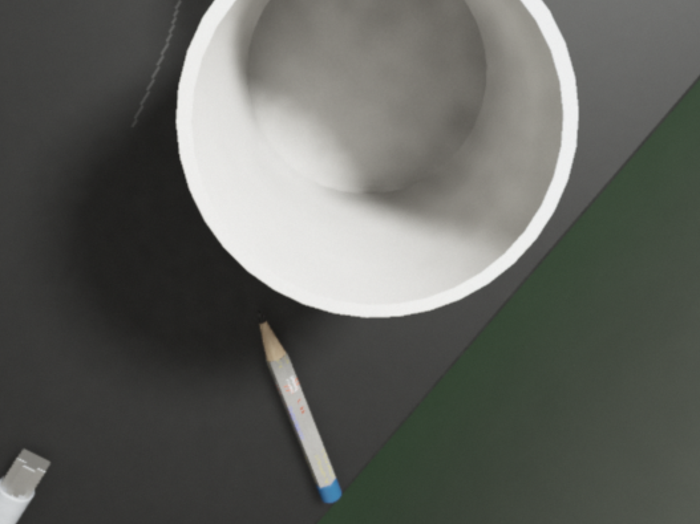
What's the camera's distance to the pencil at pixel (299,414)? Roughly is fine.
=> 30 cm
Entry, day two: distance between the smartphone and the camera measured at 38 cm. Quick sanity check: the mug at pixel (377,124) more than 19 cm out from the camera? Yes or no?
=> yes
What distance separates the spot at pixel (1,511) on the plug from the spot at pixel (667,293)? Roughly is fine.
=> 54 cm
